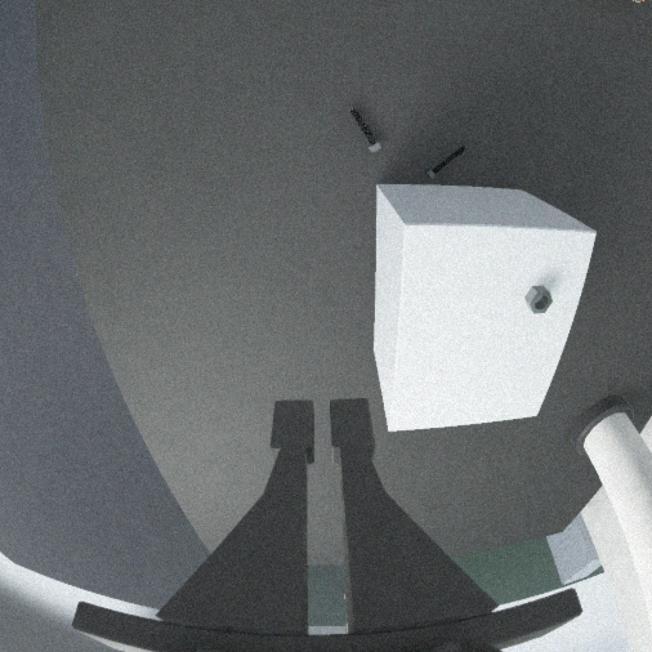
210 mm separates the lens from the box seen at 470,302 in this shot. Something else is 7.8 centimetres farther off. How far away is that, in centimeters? That comes to 28.8 centimetres.
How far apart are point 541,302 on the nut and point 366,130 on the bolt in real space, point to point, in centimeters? It comes to 17 centimetres.
